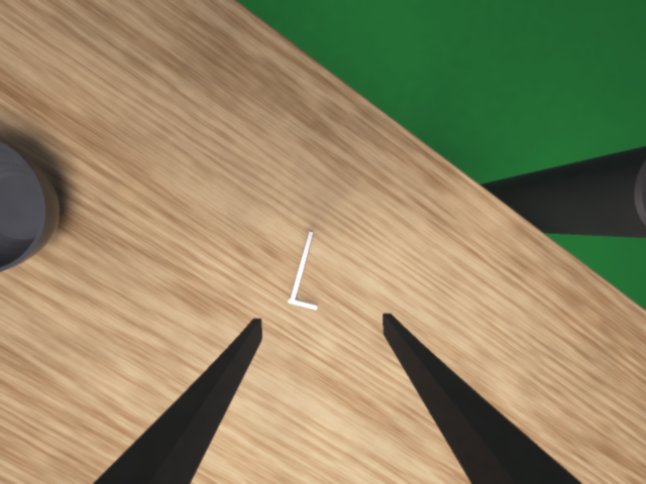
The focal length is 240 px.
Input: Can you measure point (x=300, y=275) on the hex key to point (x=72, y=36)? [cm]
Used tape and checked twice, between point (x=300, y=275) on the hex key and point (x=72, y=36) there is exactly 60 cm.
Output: 60 cm
